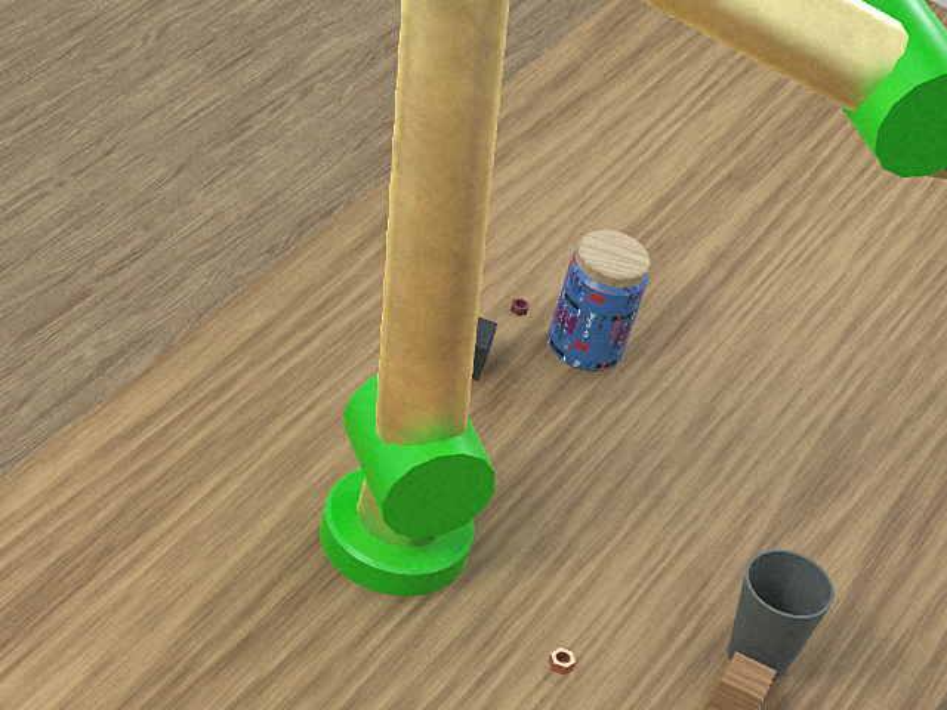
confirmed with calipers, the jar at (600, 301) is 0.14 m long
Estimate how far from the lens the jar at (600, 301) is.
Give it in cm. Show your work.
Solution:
True size = 14.0 cm (your figure)
Edges: (576, 368), (621, 234)
Size in the image = sqrt((621 - 576)^2 + (368 - 234)^2) = 141 px
Focal length ≈ 2470 px
Depth = focal length * true size / size in the image = 2470 * 14.0 / 141 = 245.2 cm
